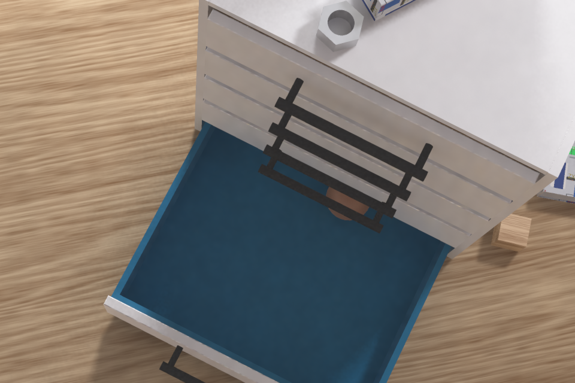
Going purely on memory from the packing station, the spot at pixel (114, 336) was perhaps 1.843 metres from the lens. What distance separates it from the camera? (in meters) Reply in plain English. It's 1.544 metres away.
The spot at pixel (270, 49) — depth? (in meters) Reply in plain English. Close to 1.167 metres.
